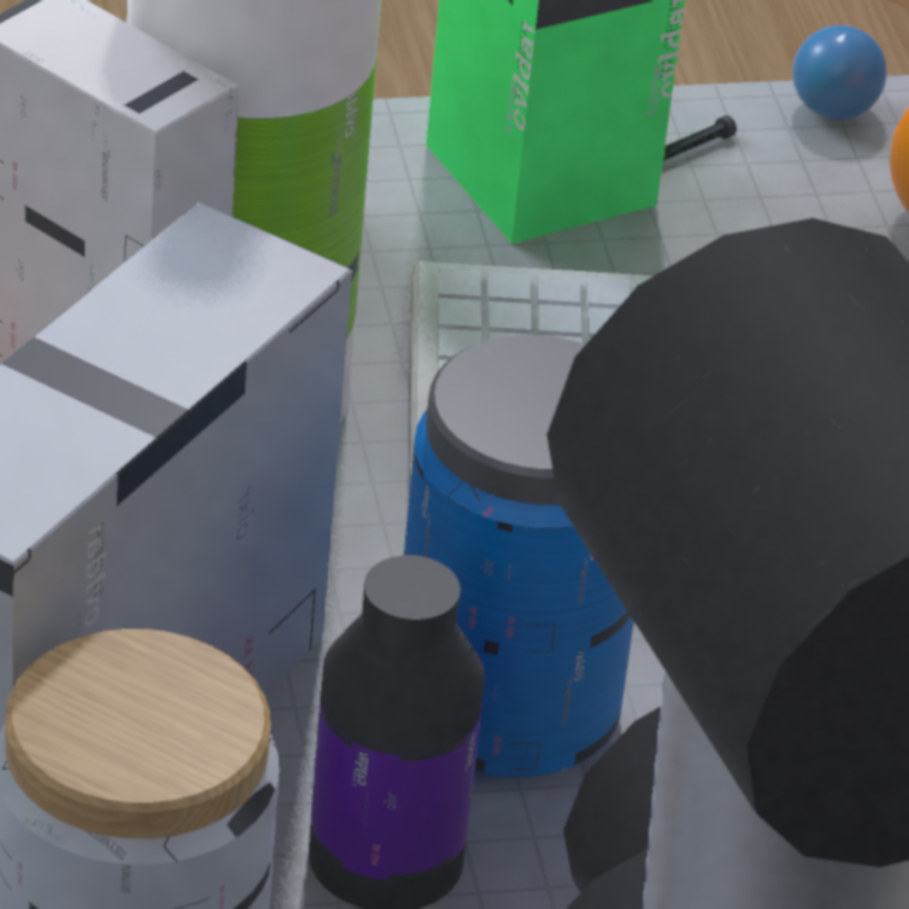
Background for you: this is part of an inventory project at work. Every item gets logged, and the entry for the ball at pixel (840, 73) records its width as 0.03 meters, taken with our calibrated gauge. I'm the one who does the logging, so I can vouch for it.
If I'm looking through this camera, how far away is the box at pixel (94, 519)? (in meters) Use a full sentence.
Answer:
Measured from the camera, the box at pixel (94, 519) is 0.99 meters away.
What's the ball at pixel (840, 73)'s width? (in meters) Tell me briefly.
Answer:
The width of the ball at pixel (840, 73) is 0.03 meters.
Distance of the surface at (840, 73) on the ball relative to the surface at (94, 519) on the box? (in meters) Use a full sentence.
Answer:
Between the surface at (94, 519) on the box and the surface at (840, 73) on the ball, the distance is 0.43 meters.
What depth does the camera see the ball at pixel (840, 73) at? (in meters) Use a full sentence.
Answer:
Relative to the camera, the ball at pixel (840, 73) sits at a depth of 1.32 meters.
